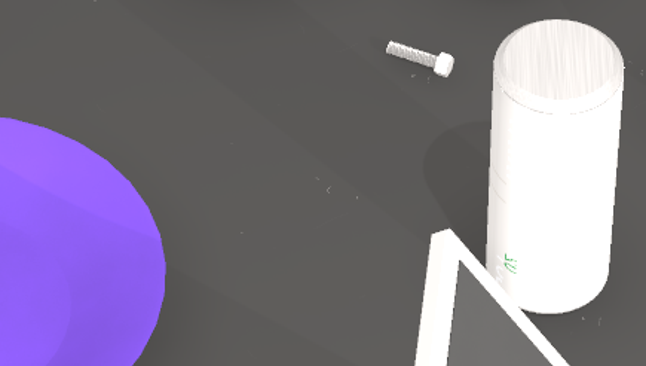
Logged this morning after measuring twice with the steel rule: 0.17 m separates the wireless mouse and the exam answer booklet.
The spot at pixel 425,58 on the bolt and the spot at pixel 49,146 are 0.18 m apart.
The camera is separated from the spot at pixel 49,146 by 1.58 m.
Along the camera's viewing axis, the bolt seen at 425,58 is 1.64 m out.
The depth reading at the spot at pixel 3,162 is 1.58 m.
